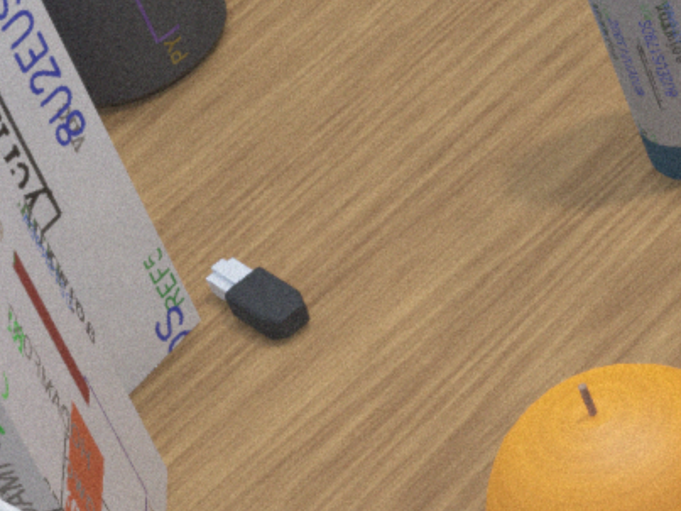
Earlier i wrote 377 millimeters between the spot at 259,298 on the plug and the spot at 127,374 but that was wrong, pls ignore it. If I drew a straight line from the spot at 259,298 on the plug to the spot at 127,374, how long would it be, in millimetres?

50 millimeters

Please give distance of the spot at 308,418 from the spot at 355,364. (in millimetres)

25 millimeters

